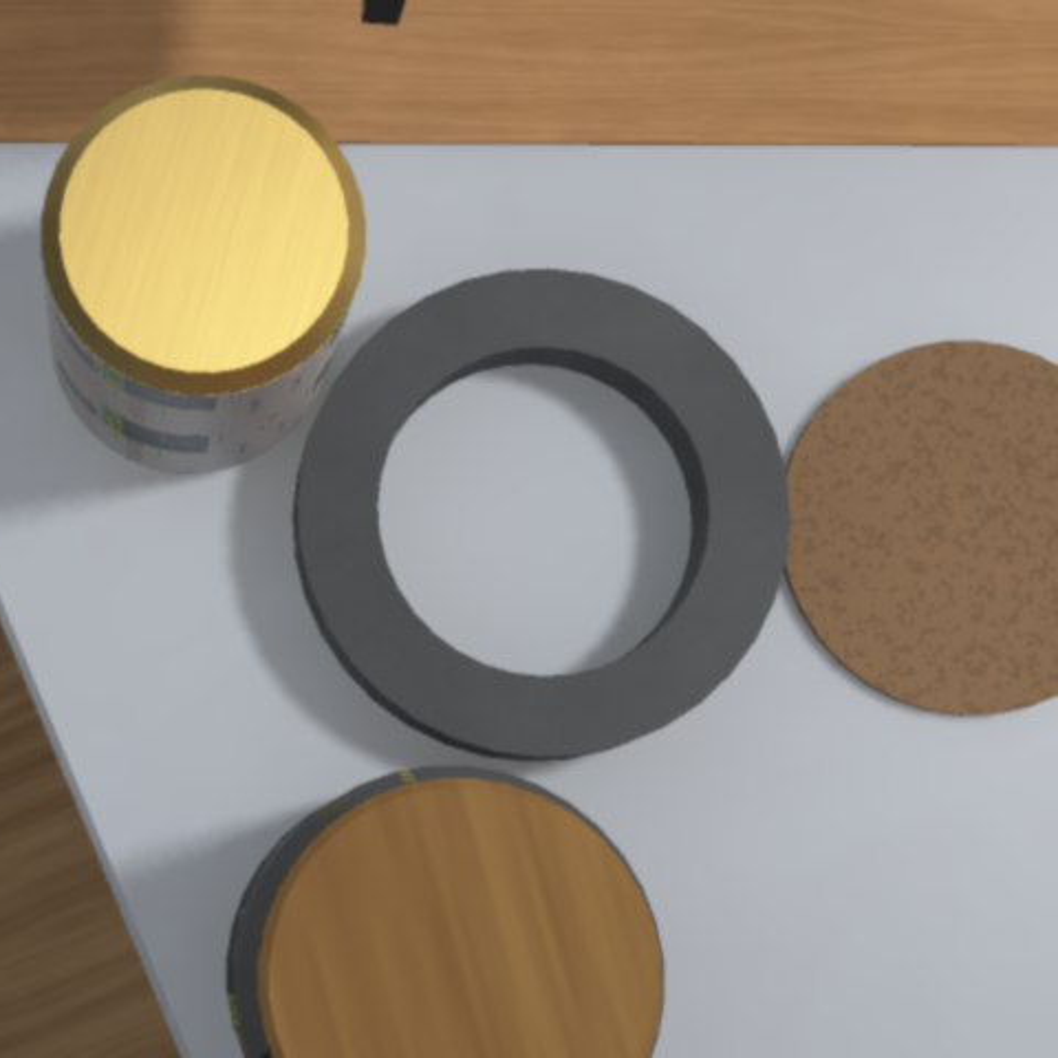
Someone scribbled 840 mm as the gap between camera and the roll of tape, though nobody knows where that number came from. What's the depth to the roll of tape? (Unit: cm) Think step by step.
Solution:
Actual size ≈ 11.2 cm
Endpoints: (321, 406), (761, 626)
Size in the image = √((761 − 321)² + (626 − 406)²) = 492 px
Focal length ≈ 3270 px
Depth = focal length × actual size ÷ size in the image = 3270 × 11.2 ÷ 492 = 74.4 cm
